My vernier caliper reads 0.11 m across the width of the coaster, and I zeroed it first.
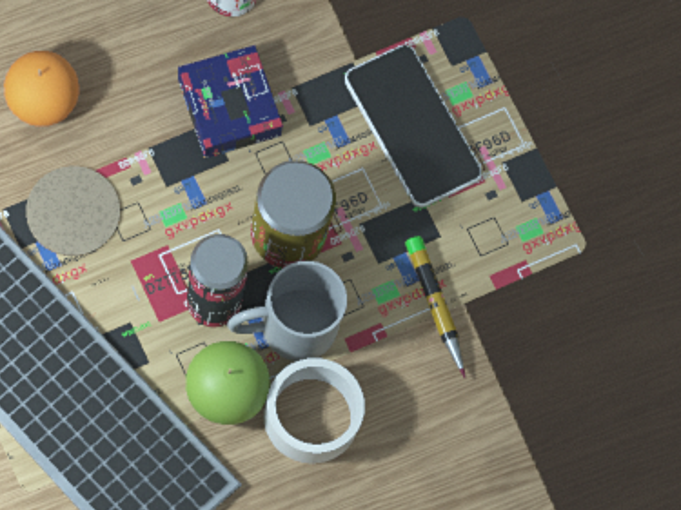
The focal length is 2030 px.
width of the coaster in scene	0.11 m
